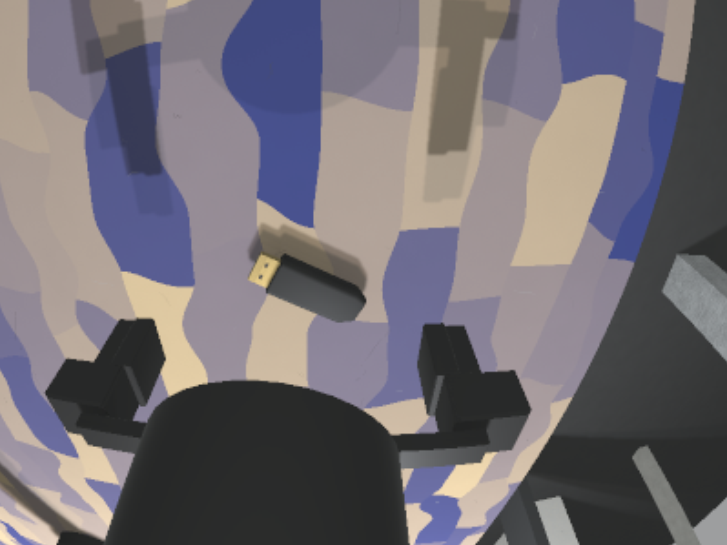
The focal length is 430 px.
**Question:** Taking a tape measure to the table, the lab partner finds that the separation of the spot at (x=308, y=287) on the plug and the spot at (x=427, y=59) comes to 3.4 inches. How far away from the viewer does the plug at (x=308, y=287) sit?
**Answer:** 5.9 inches.

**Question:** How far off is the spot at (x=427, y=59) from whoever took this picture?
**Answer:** 4.7 inches.

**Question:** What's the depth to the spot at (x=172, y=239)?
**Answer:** 5.7 inches.

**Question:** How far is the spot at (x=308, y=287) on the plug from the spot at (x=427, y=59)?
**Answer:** 3.4 inches.

